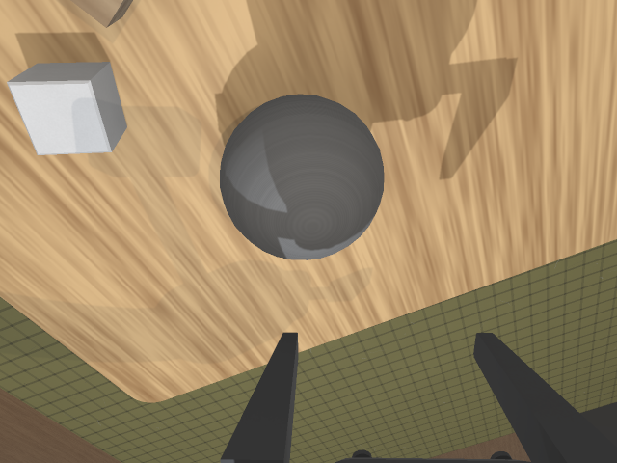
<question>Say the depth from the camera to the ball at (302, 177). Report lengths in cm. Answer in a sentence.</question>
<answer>The camera sees the ball at (302, 177) at a depth of 14.8 centimeters.</answer>
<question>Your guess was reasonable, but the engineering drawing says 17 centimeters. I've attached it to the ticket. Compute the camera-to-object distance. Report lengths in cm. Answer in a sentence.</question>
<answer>The depth of the ball at (302, 177) is 17 centimeters.</answer>
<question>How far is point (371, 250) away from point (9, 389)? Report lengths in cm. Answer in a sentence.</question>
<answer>The distance from point (371, 250) to point (9, 389) is 33.5 centimeters.</answer>
